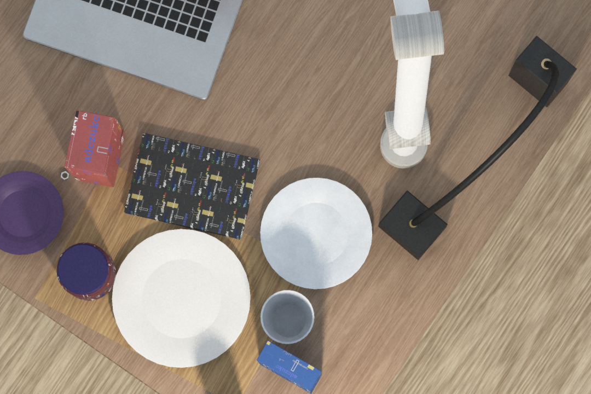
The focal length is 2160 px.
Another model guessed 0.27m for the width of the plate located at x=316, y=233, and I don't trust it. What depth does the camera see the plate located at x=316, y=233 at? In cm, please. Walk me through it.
True size ≈ 18.4 cm
Edges: (260, 233), (371, 233)
Apparent size = 371 - 260 = 111 px
Depth = focal length * true size / apparent size = 2160 * 18.4 / 111 = 358.1 cm
